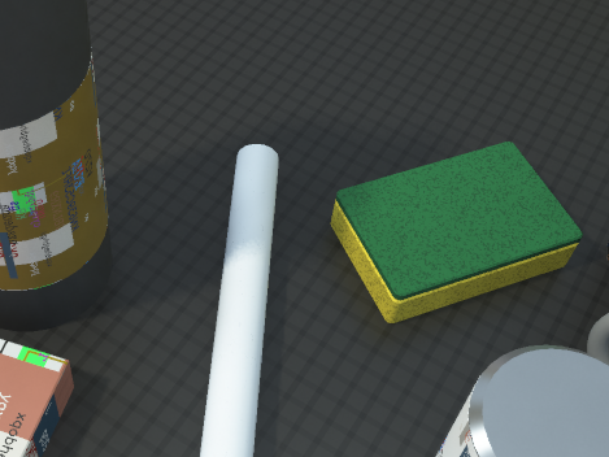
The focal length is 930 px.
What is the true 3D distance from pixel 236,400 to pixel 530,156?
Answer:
26.1 centimetres
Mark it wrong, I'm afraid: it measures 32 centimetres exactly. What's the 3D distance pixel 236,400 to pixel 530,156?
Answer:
32 centimetres
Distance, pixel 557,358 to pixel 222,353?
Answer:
19.8 centimetres
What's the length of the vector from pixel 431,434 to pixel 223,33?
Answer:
38 centimetres
